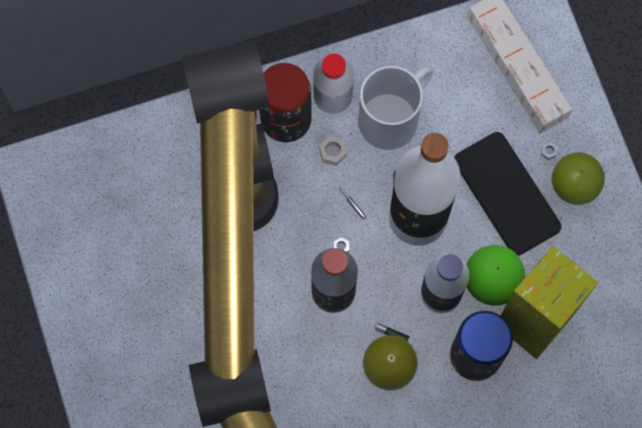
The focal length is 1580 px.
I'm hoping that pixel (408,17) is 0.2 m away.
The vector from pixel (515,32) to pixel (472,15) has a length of 0.06 m.
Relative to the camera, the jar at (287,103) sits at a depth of 1.94 m.
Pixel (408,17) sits 2.85 m from the camera.
